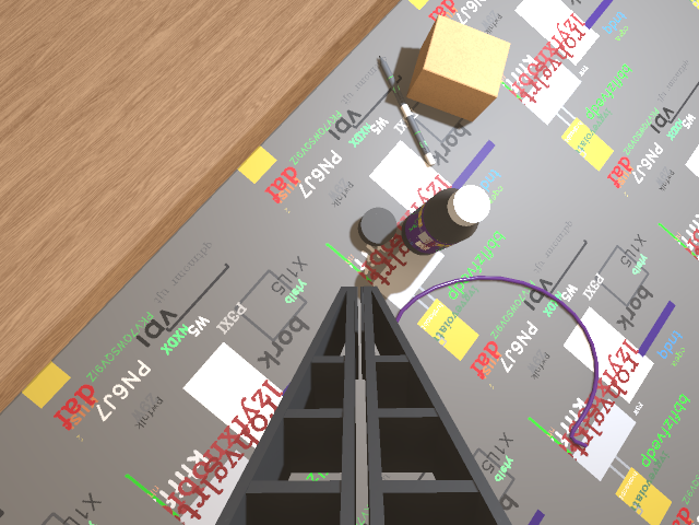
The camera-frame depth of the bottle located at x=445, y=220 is 14 inches.
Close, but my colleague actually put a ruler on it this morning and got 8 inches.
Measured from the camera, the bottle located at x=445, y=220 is 8 inches away.
